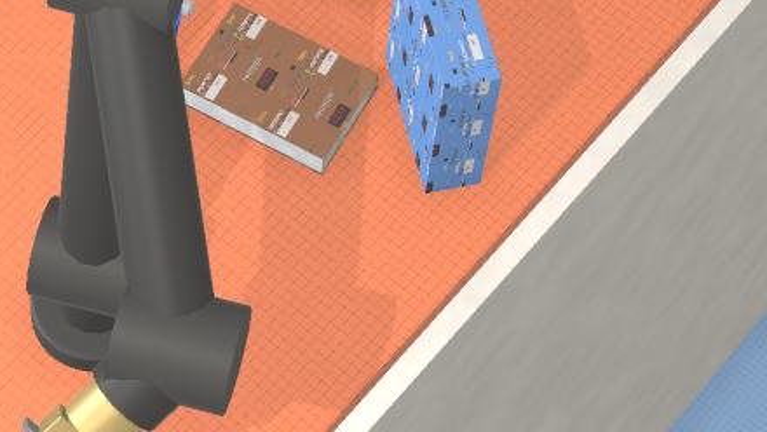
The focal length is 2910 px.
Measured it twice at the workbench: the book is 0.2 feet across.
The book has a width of 0.2 feet.
